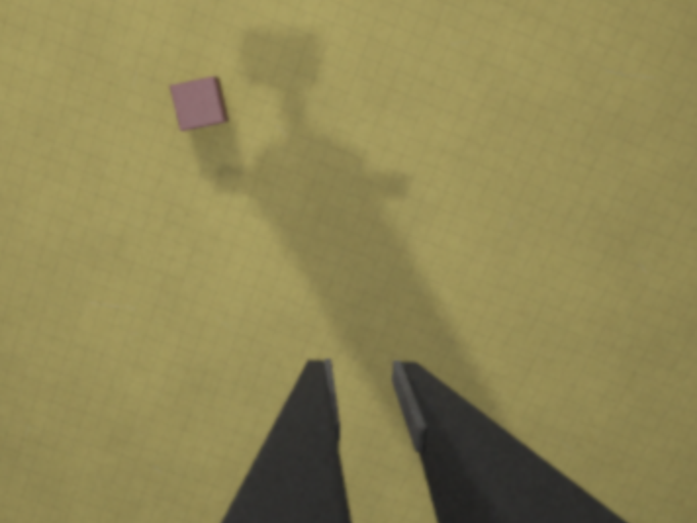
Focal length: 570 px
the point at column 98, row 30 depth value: 369 millimetres
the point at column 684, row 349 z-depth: 471 millimetres
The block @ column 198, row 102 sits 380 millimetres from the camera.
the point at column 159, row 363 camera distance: 459 millimetres
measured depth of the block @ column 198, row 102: 380 millimetres
